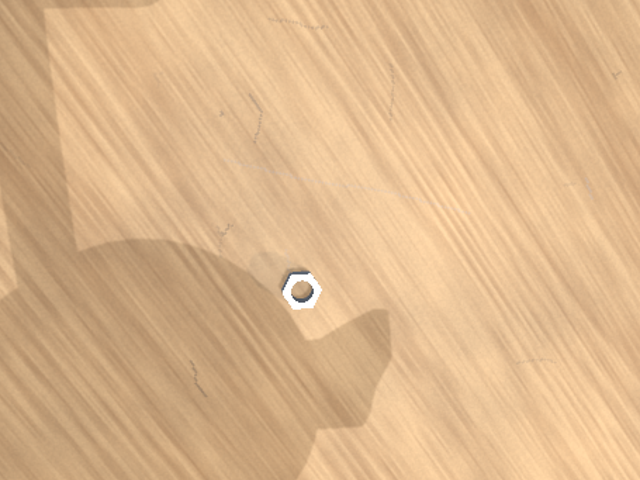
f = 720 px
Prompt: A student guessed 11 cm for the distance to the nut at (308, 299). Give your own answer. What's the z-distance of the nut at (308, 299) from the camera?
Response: The camera depth at the nut at (308, 299) is 20.2 cm.

